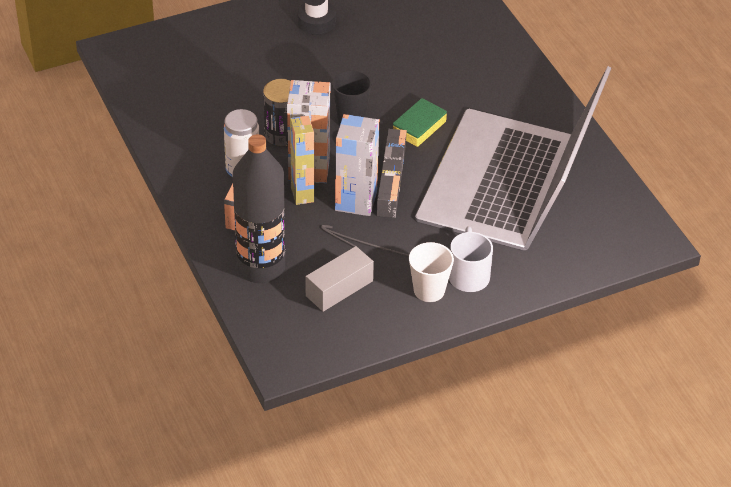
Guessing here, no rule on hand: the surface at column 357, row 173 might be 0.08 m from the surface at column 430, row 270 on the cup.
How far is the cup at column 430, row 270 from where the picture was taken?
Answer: Approx. 3.33 m.
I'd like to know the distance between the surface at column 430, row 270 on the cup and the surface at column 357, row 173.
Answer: Approx. 0.22 m.
